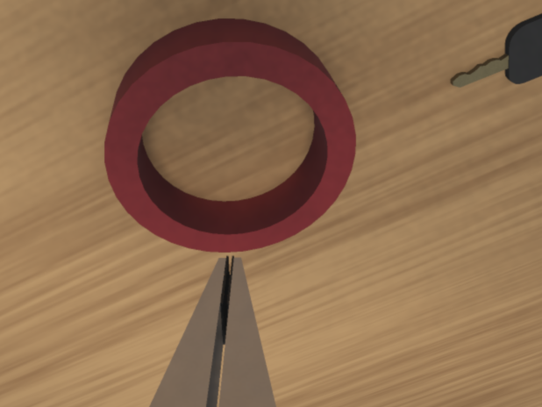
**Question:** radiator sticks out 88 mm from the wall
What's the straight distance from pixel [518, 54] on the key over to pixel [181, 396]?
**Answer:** 189 mm

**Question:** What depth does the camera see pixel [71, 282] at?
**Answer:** 237 mm

